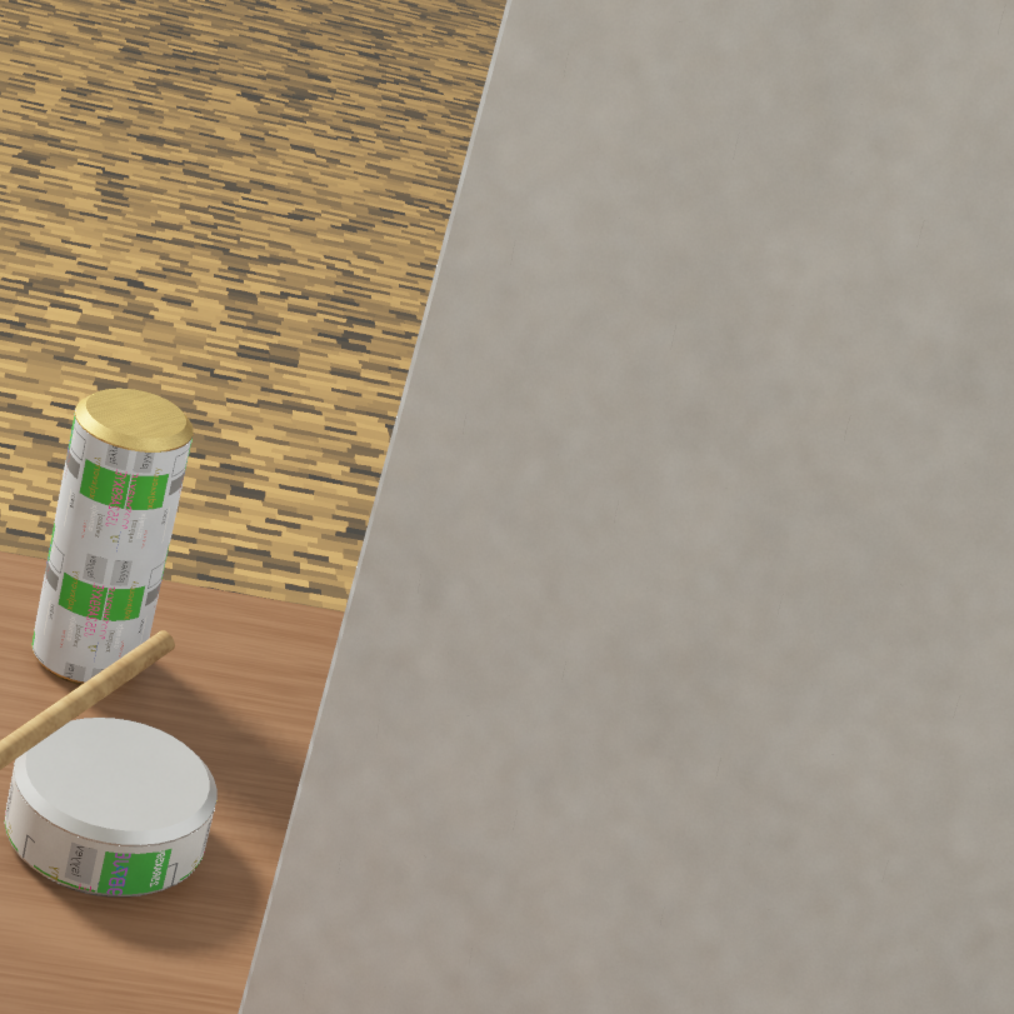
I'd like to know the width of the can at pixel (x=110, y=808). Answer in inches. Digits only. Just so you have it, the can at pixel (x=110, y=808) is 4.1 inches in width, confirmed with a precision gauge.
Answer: 4.1
